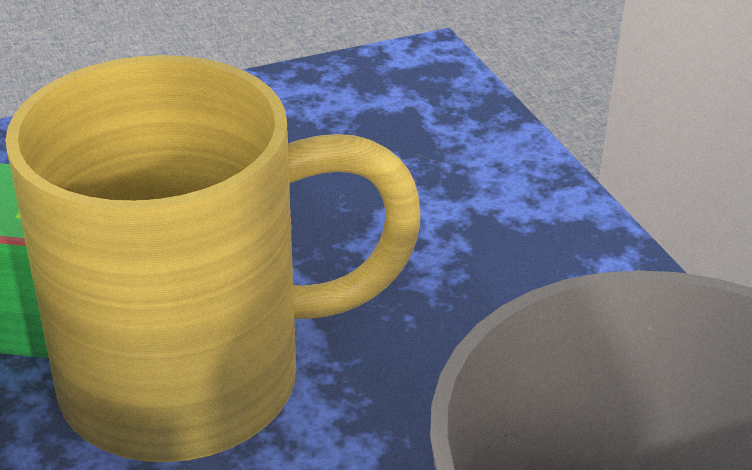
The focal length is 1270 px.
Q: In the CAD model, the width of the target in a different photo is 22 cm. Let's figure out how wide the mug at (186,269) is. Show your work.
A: Distance from the camera ~ 33.7 cm
Edges: (33, 283), (419, 206)
Size in the image = sqrt((419 - 33)**2 + (283 - 206)**2) = 394 px
True size = distance from the camera * size in the image / focal length = 33.7 * 394 / 1270 = 10.5 cm
